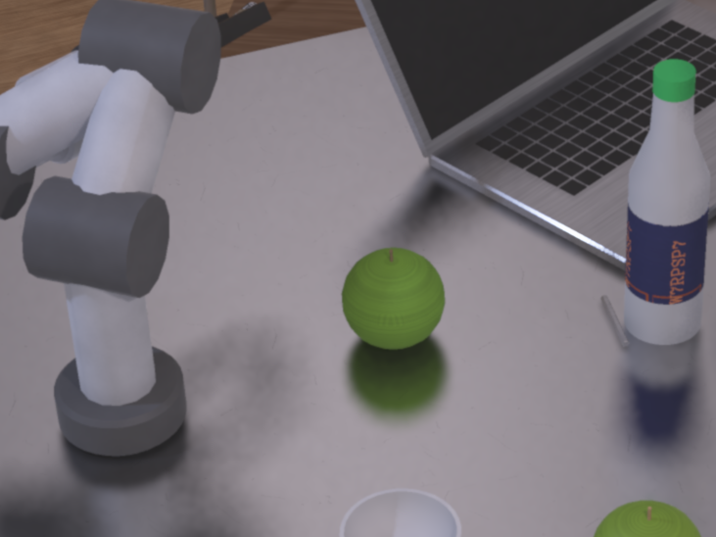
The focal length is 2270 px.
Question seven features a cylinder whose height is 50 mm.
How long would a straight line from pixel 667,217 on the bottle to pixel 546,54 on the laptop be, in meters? approximately 0.38 m
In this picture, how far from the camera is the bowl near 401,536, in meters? approximately 1.58 m
